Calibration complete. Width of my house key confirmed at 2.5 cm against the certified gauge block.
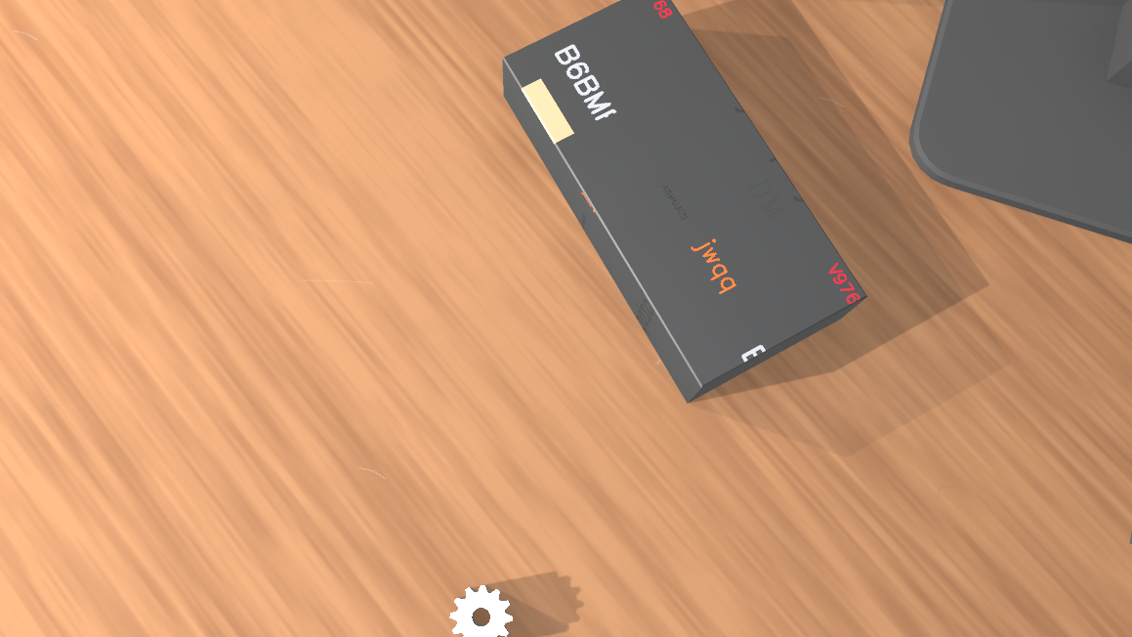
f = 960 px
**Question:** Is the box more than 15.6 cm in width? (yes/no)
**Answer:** no

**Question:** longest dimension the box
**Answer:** 19.4 cm

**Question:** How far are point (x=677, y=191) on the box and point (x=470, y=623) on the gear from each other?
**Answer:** 22.6 cm

